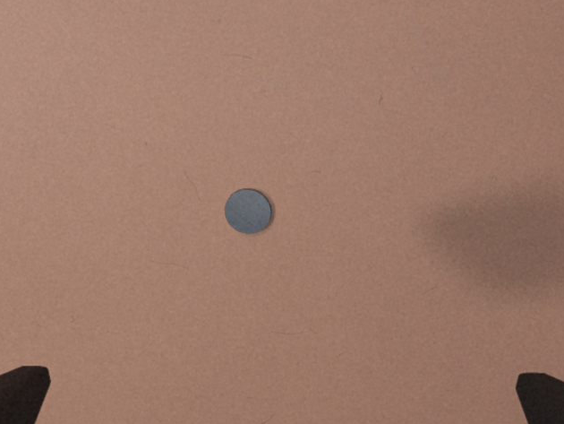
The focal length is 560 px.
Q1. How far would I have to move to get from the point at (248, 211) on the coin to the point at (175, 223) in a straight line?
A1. ~3.1 cm

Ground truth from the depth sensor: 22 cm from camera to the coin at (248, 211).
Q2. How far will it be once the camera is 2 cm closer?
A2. That would be 20 cm.

